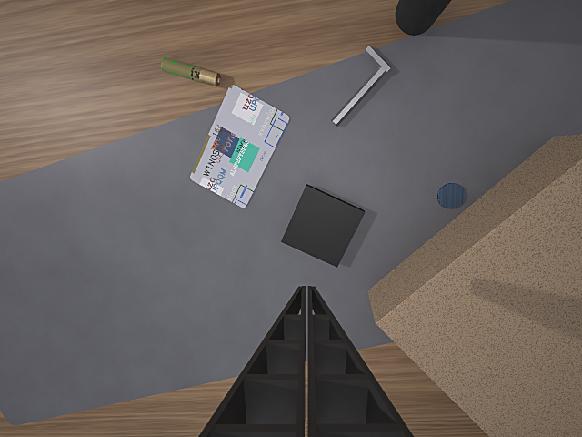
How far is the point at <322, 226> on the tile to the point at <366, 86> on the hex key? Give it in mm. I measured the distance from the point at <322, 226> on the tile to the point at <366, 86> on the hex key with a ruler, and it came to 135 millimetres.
It comes to 135 millimetres.
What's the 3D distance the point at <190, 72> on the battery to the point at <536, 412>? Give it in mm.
Straight line: 434 millimetres.
